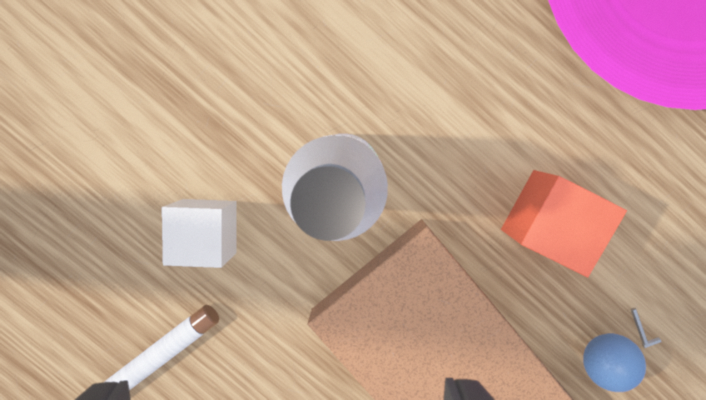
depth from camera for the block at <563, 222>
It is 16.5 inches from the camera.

16.5 inches from the camera.

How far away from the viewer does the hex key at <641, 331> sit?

It's 19.4 inches away.

